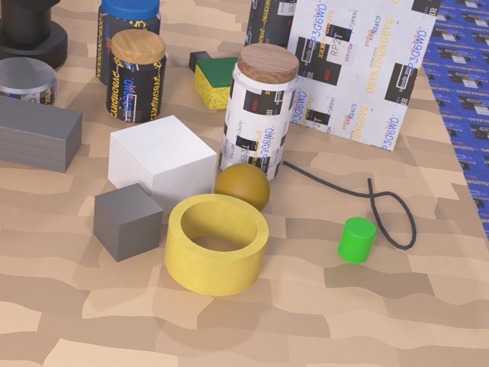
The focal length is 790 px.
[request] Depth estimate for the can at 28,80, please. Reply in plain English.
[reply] The can at 28,80 is at a depth of 95.6 centimetres.
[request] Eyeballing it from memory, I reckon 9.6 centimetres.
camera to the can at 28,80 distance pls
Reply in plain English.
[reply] The range from the camera to the can at 28,80 is 95.6 centimetres.
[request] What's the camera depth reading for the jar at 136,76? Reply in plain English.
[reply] Seen from the camera, the jar at 136,76 lies at a depth of 93.3 centimetres.
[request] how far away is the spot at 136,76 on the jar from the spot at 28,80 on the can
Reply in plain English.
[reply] In the real scene, the spot at 28,80 on the can and the spot at 136,76 on the jar are separated by 13.6 centimetres, point to point.
